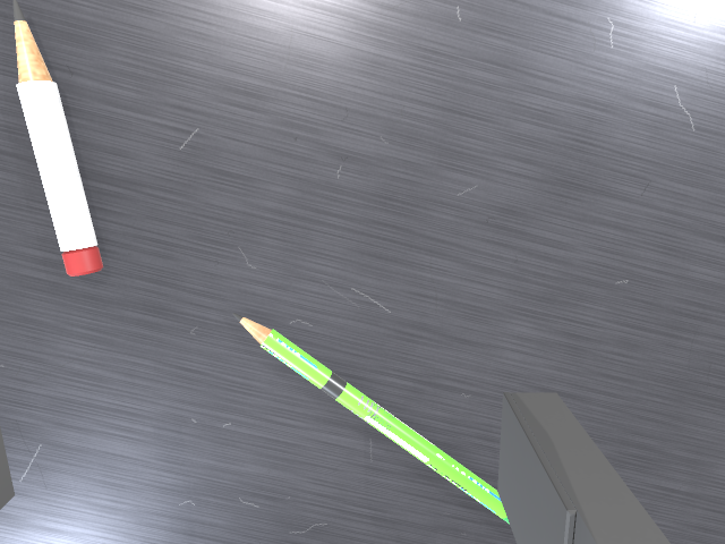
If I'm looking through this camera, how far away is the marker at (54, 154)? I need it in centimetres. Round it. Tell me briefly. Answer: Approximately 17 centimeters.
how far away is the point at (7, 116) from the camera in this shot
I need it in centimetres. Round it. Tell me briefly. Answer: Roughly 18 centimeters from the viewpoint.
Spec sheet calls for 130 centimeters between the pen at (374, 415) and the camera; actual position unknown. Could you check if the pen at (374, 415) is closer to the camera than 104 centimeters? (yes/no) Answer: yes
